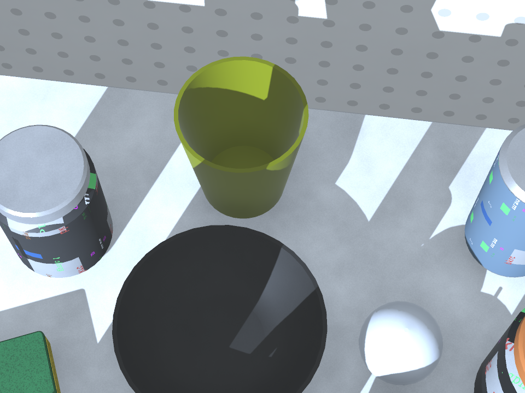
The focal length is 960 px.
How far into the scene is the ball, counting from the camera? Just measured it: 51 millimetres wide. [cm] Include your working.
Physical size = 5.1 cm (from the question)
Edge pixels: (359, 343), (442, 343)
Apparent size = 442 - 359 = 83 px
Distance from the camera = focal length · physical size / apparent size = 960 · 5.1 / 83 = 59.0 cm
